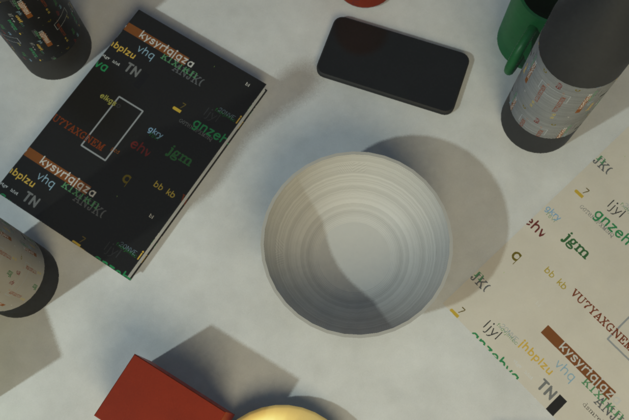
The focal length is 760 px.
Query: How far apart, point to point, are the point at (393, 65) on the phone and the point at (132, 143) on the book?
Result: 0.282 metres
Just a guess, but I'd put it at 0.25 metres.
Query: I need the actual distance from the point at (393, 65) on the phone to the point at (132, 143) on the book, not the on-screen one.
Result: 0.282 metres
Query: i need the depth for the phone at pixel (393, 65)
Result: 0.805 metres
